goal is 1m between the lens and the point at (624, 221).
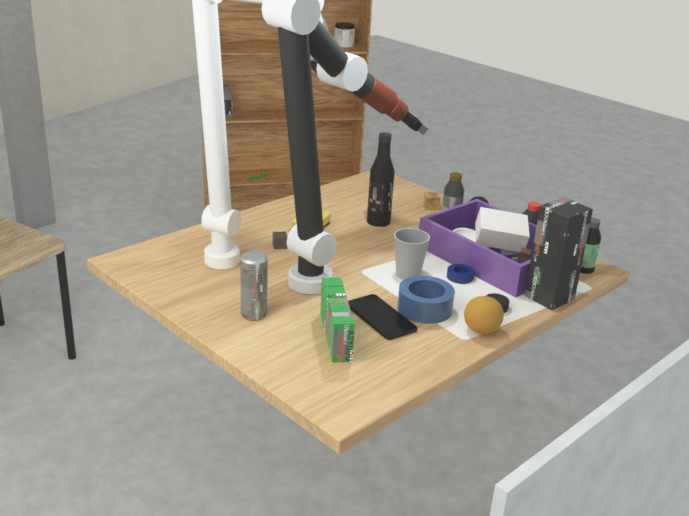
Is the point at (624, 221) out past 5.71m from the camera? no
